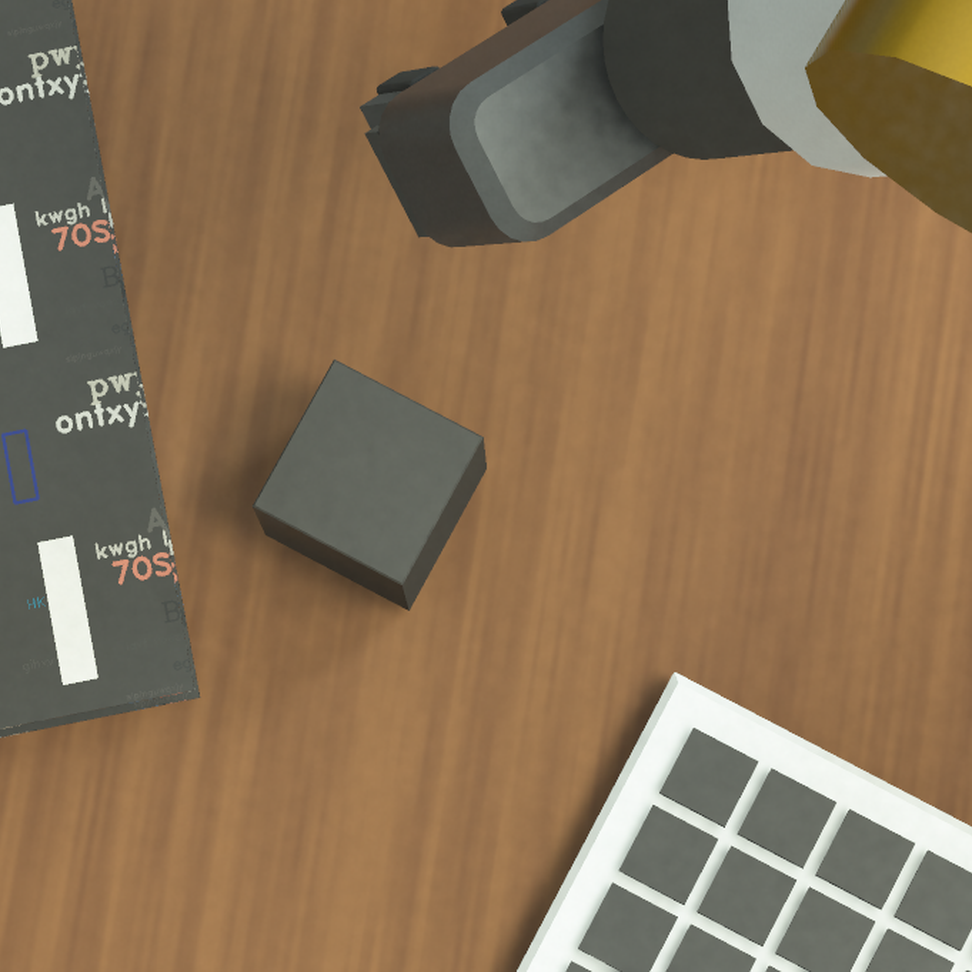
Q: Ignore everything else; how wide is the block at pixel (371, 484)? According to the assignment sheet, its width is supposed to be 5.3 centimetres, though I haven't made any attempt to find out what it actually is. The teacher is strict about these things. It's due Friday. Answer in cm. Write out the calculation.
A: Distance from the camera ≈ 80.4 cm
Edges: (290, 439), (453, 528)
Size in pixels = √((453 − 290)² + (528 − 439)²) = 186 px
Focal length ≈ 3710 px
Actual size = distance from the camera × size in pixels / focal length = 80.4 × 186 / 3710 = 4.0 cm
